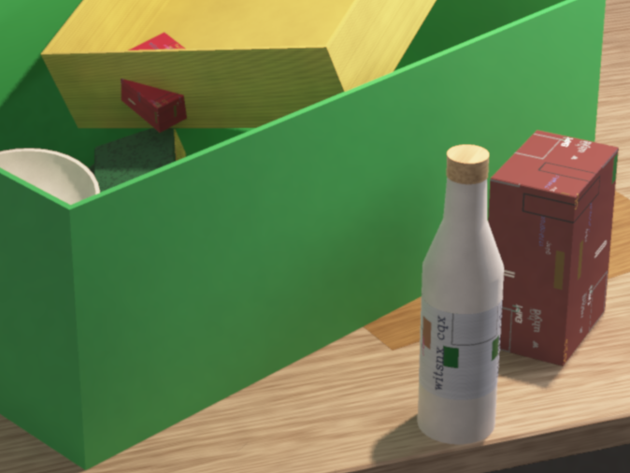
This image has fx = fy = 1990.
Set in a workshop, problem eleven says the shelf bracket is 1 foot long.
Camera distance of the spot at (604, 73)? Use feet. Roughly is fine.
7 feet

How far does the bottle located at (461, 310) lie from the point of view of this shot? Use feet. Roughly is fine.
5 feet

